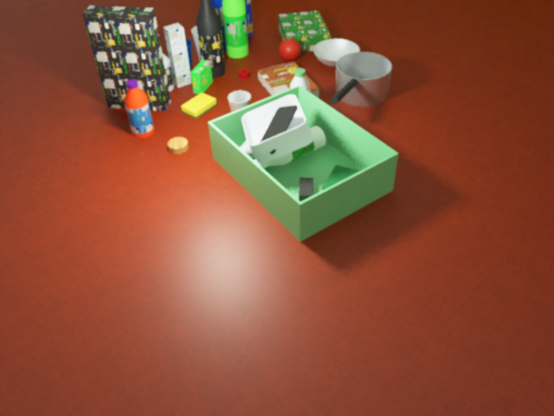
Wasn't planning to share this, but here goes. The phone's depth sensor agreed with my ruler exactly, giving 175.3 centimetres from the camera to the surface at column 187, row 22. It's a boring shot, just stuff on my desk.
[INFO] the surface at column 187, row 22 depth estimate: 175.3 centimetres
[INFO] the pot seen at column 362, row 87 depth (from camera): 134.5 centimetres
